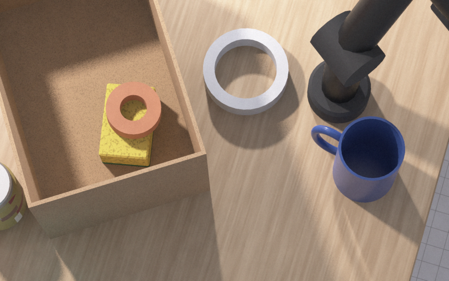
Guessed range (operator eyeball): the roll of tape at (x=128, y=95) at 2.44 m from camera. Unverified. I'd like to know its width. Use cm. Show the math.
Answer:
Distance from the camera ~ 161.0 cm
Endpoints: (106, 113), (160, 107)
Size in pixels = sqrt((160 - 106)**2 + (113 - 107)**2) = 54 px
Focal length ~ 1370 px
Real size = distance from the camera * size in pixels / focal length = 161.0 * 54 / 1370 = 6.3 cm
